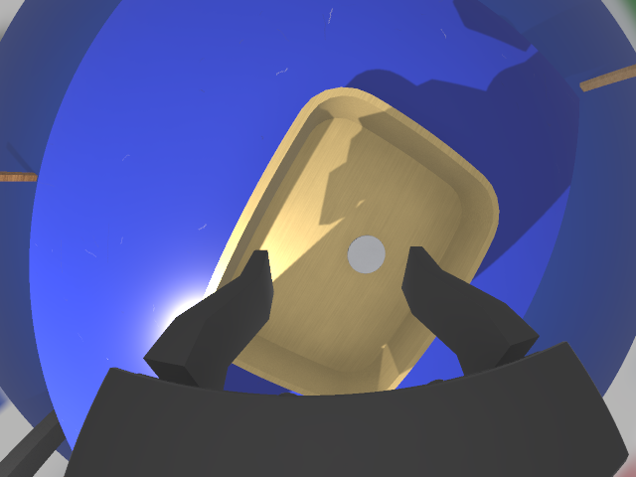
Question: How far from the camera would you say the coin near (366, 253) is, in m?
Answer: 0.152

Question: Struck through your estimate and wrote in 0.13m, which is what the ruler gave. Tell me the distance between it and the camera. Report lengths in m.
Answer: 0.13

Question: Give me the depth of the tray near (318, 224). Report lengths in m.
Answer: 0.129

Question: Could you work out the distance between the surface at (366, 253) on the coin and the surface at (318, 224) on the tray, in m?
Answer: 0.03

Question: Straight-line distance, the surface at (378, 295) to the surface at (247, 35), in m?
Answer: 0.176

